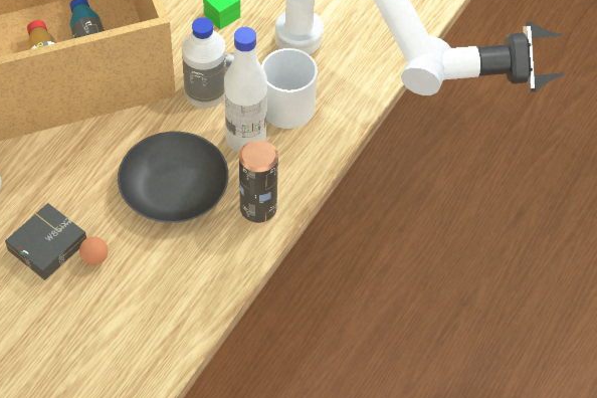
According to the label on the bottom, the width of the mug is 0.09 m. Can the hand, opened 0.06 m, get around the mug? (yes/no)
no

